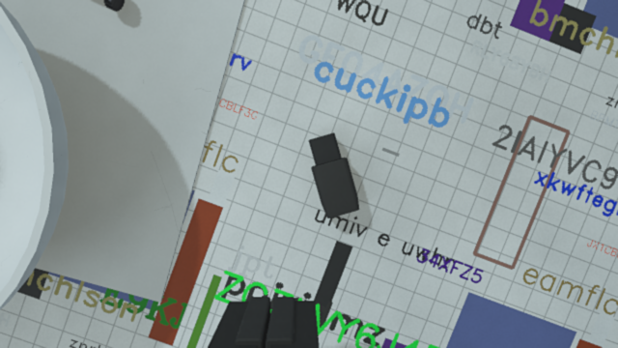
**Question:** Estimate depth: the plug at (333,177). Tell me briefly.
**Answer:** I'd say 152 millimeters.

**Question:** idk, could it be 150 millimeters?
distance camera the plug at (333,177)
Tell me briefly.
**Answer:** About 152 millimeters.

